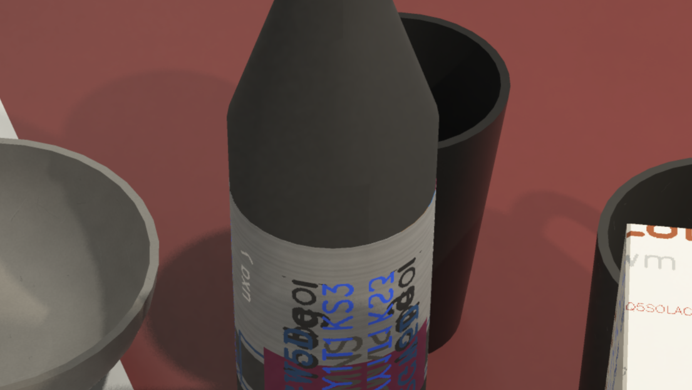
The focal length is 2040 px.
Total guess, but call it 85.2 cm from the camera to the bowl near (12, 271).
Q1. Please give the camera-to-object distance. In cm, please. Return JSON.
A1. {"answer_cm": 71.7}

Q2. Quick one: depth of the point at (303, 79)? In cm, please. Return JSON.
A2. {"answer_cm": 54.5}

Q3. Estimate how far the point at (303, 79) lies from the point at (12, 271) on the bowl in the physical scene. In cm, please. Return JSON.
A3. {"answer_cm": 21}

